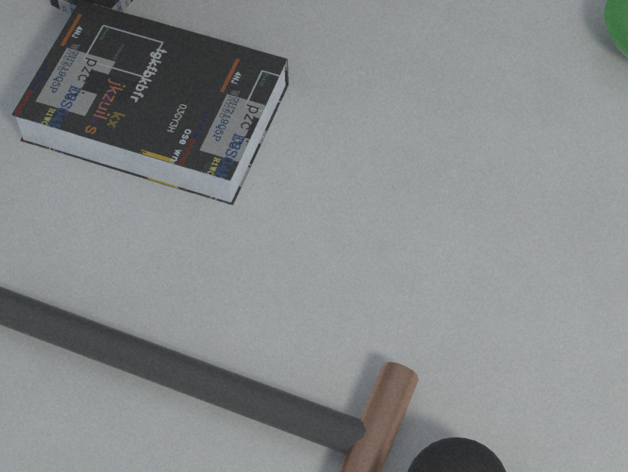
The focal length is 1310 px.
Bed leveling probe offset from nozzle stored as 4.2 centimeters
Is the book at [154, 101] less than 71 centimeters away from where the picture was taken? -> no
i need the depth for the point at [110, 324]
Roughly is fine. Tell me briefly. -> Close to 93 centimeters.
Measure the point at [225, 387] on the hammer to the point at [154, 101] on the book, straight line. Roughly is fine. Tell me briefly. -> ~24 centimeters
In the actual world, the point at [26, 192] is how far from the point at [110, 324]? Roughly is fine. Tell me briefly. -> 13 centimeters or so.
